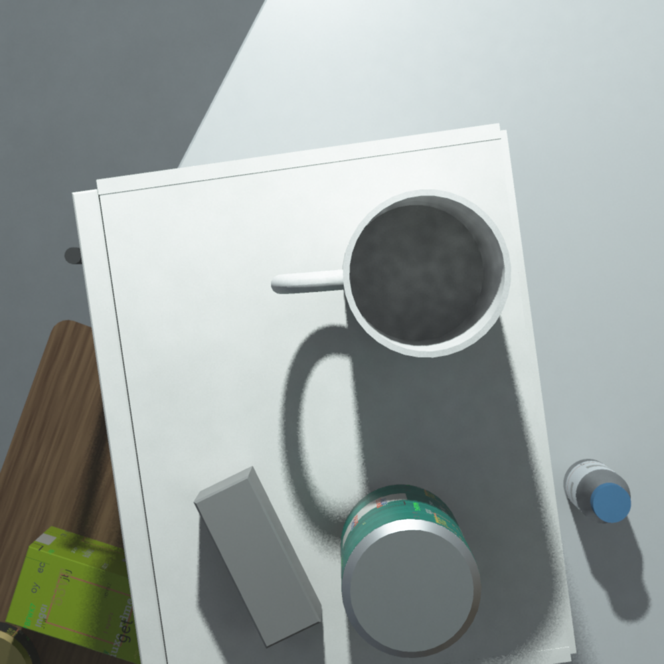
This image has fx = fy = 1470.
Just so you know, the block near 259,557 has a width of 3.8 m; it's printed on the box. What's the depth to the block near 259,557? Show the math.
3.8 m can't be right, so I'll go by the picture.
Actual span: about 3.8 cm
Edge pixels: (228, 572), (290, 542)
Span in pixels = sqrt((290 - 228)^2 + (572 - 542)^2) = 69 px
Distance from the camera = focal length * actual span / span in pixels = 1470 * 3.8 / 69 = 81.0 cm
